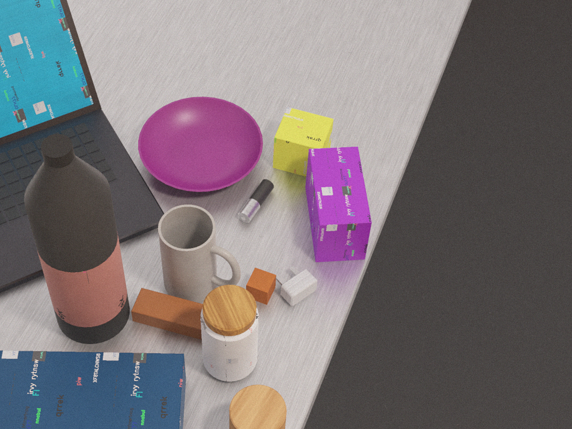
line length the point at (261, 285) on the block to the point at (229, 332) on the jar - 14.8 cm
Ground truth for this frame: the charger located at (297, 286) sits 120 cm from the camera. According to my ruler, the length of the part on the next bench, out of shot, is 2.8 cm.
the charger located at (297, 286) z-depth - 120 cm
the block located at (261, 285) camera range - 119.4 cm
